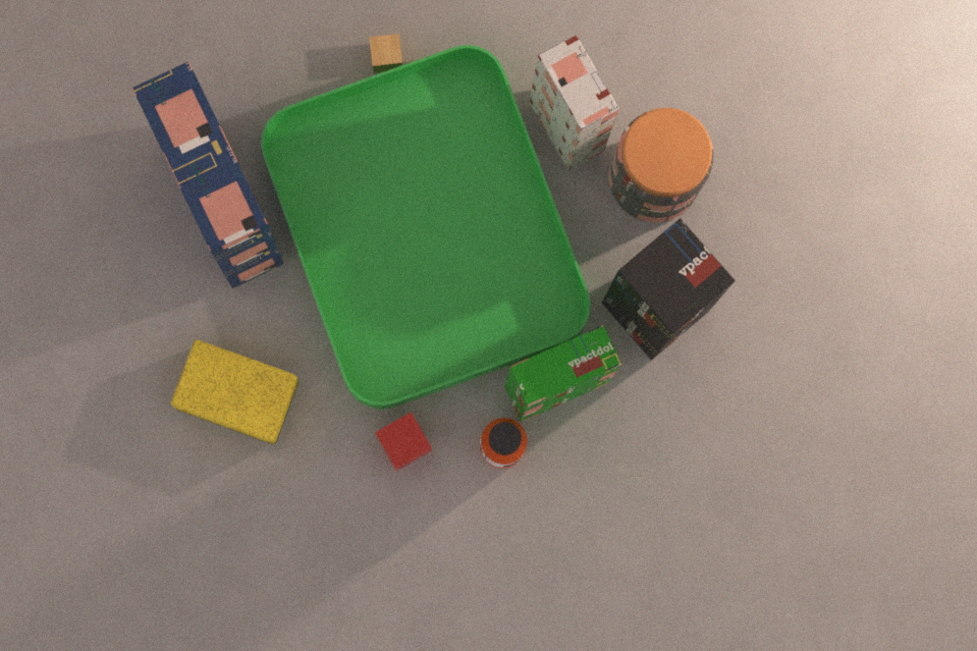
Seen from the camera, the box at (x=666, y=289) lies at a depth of 198cm.
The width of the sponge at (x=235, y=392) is 7cm.
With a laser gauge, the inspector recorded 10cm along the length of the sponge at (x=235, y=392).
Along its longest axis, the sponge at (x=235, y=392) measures 10cm.
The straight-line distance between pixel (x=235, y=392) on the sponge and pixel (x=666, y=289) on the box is 41cm.
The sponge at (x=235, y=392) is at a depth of 202cm.
